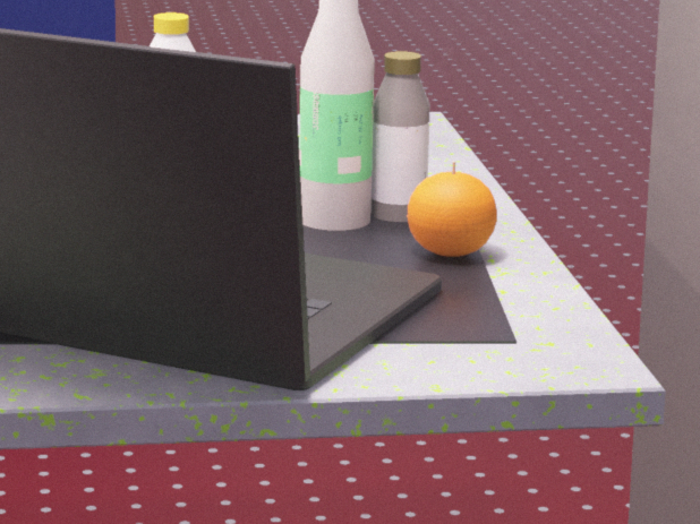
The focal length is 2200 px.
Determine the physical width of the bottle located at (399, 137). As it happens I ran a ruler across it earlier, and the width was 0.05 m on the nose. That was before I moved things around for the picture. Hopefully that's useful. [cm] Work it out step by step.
Actual size = 5.0 cm (from the question)
So the width is 5.0 cm.
